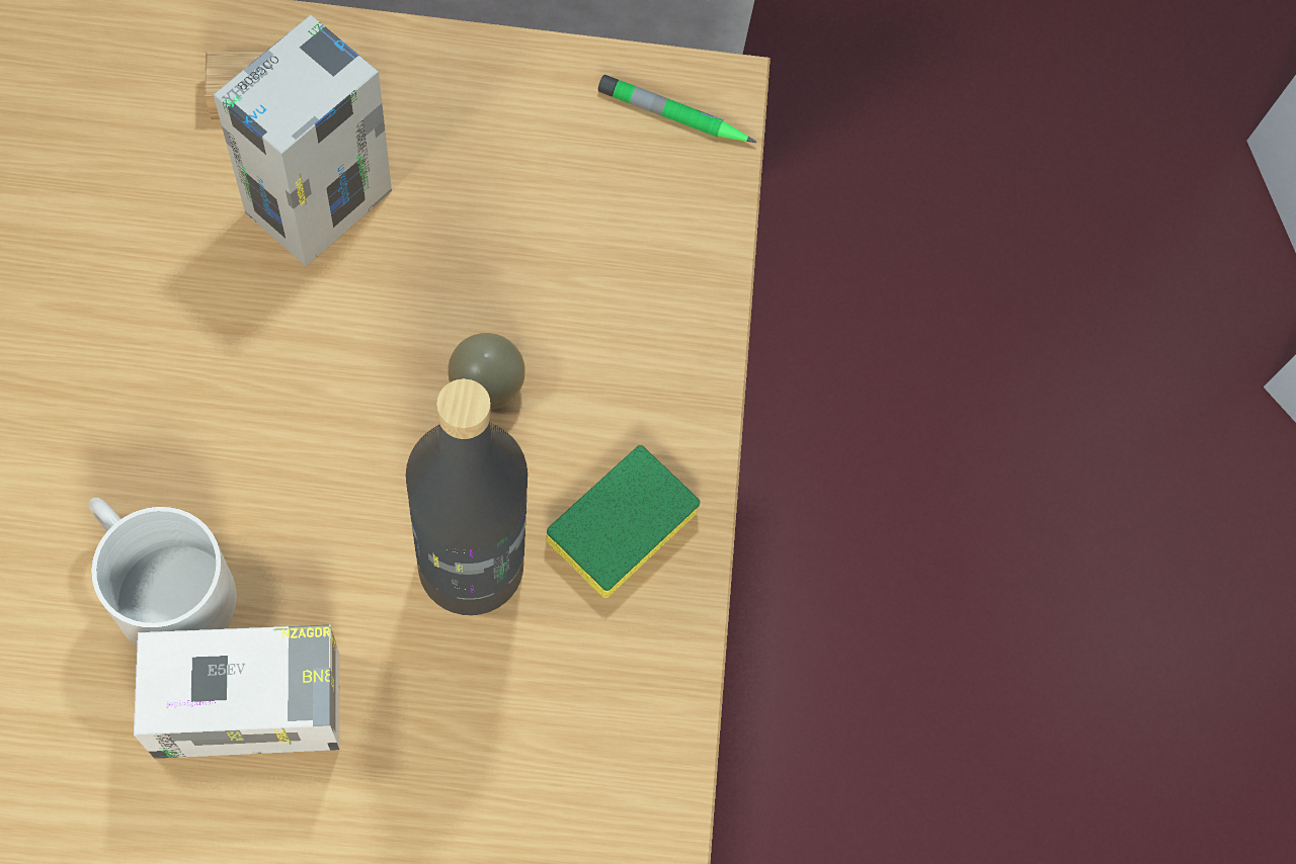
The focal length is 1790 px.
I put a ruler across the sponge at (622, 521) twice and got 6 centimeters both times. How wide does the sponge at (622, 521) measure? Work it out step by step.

Real size = 6.0 cm (as stated)
Answer: 6.0 cm
